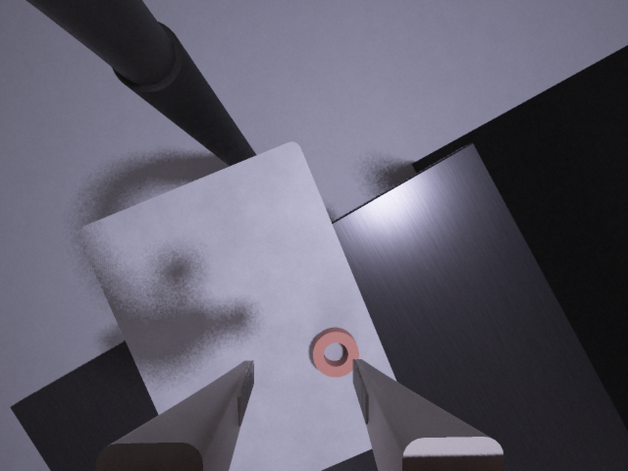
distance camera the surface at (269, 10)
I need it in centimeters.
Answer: about 120.5cm
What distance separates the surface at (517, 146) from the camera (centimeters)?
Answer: about 68.5cm
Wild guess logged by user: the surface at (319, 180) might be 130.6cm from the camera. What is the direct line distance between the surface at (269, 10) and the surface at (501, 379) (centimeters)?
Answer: about 132.8cm
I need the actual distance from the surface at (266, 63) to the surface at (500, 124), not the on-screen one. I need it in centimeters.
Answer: about 86.1cm
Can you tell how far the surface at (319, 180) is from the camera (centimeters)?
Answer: about 123.3cm
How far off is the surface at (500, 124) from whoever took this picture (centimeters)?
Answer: about 69.5cm
